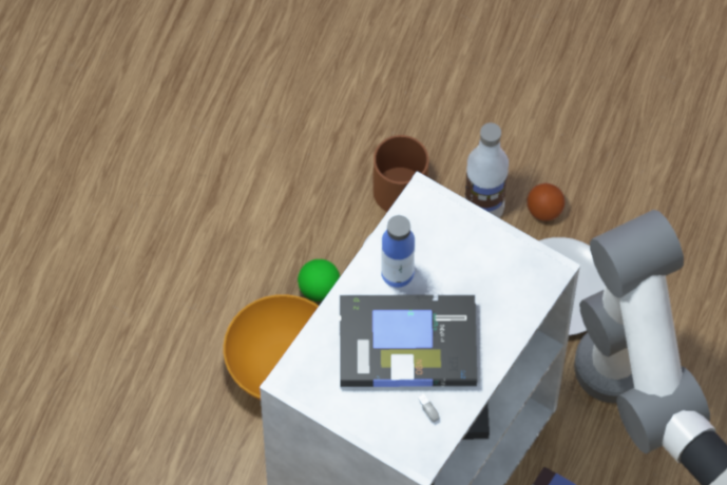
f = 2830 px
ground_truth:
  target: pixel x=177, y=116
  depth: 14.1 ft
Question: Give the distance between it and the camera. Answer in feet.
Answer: 14.1 ft

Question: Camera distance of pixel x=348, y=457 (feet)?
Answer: around 11.8 ft

